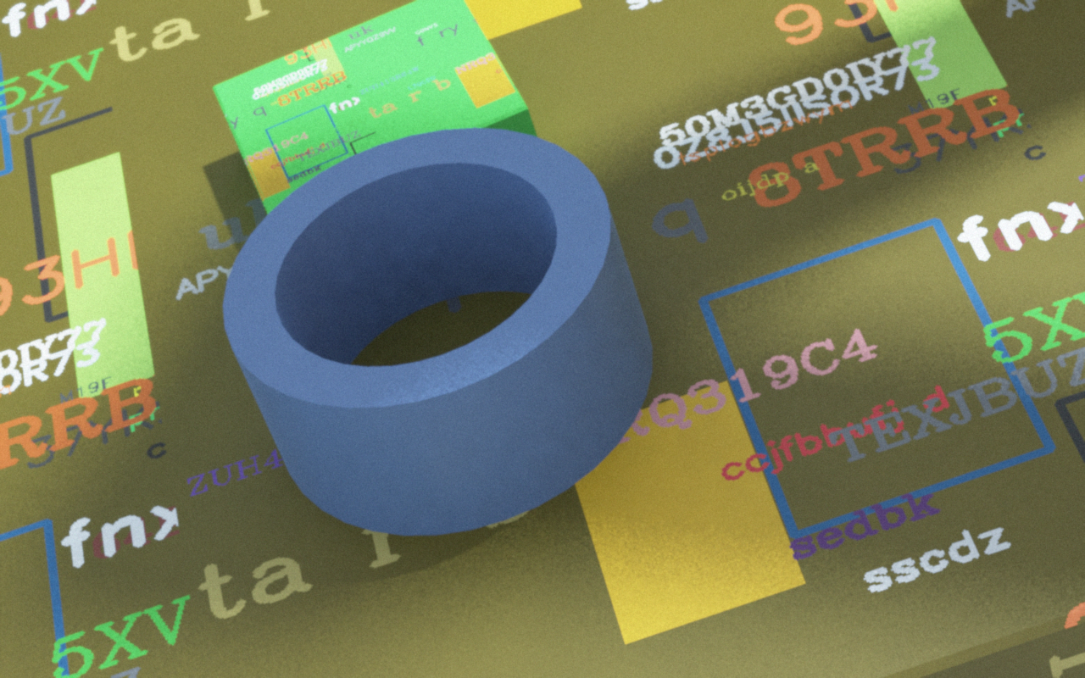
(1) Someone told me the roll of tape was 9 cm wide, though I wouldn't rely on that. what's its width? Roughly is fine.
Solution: I'd estimate 10 cm.
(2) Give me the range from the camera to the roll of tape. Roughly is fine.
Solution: 71 cm, roughly.
